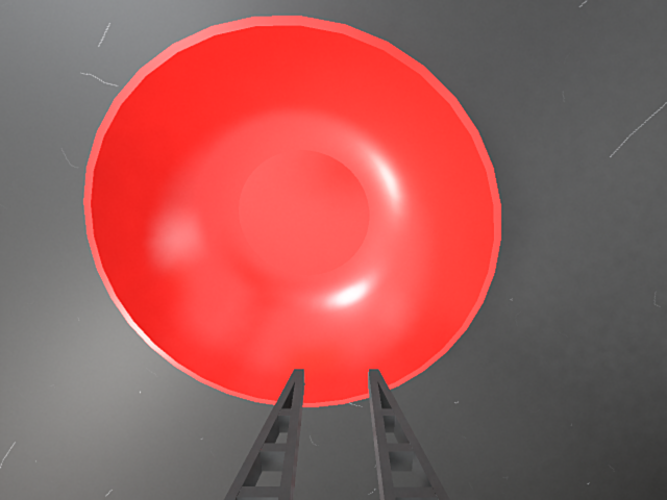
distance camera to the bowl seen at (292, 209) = 22cm
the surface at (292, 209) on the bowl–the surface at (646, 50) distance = 20cm
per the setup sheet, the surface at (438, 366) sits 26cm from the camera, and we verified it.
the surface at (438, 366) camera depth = 26cm
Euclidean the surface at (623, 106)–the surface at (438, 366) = 19cm
